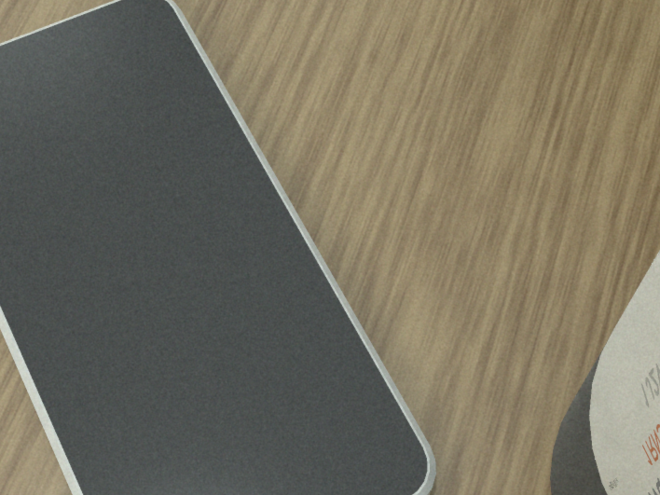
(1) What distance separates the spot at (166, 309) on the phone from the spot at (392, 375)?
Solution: 5.3 cm
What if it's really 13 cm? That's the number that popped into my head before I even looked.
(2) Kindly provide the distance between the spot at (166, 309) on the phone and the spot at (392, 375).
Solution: 5.3 cm
